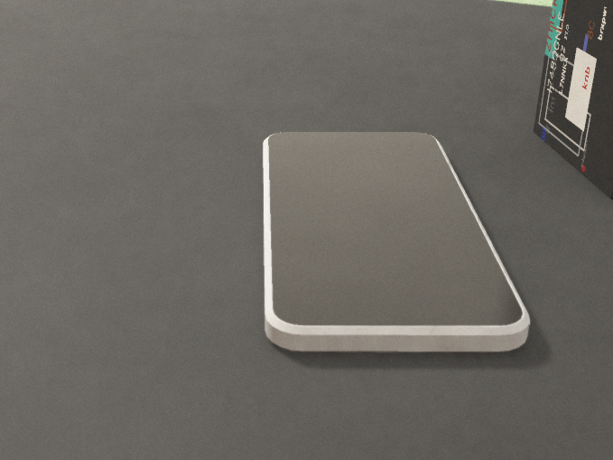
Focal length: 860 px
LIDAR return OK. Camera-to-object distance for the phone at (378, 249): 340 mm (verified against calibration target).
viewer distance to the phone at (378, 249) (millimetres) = 340
